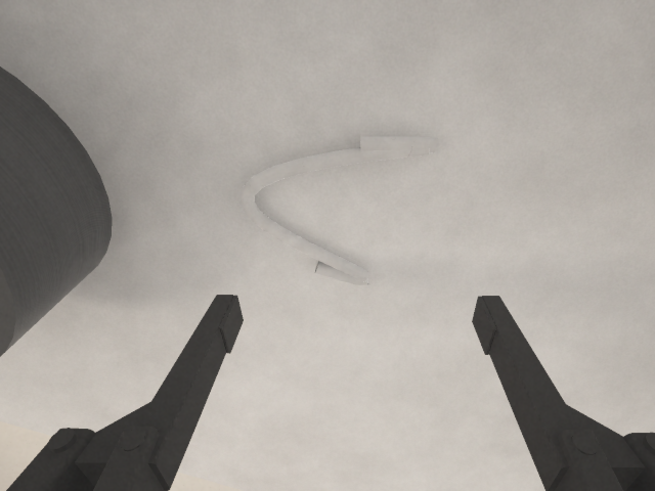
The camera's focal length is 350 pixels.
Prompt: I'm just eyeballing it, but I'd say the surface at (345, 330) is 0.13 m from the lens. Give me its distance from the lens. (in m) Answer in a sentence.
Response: That's 0.172 m.

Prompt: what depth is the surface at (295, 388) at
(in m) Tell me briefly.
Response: 0.198 m from the camera.

